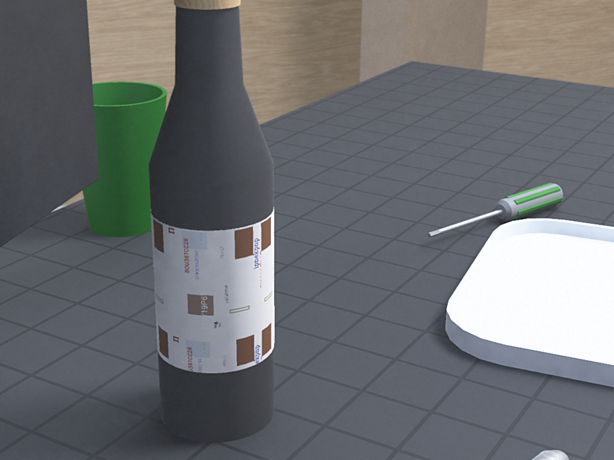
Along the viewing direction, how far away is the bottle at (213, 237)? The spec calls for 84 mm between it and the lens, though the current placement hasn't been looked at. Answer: 472 mm.
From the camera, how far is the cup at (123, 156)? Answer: 737 mm.
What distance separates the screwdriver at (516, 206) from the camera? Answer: 798 mm.
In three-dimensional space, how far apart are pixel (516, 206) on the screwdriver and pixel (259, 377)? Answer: 353 mm.
